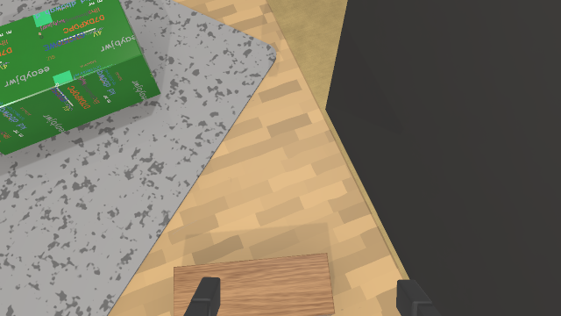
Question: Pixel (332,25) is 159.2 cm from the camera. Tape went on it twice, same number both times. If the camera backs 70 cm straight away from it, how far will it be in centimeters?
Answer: 229.2 cm

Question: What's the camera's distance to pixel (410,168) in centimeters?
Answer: Approximately 97.5 cm

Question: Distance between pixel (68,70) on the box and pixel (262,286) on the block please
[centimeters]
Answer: Approximately 22.7 cm

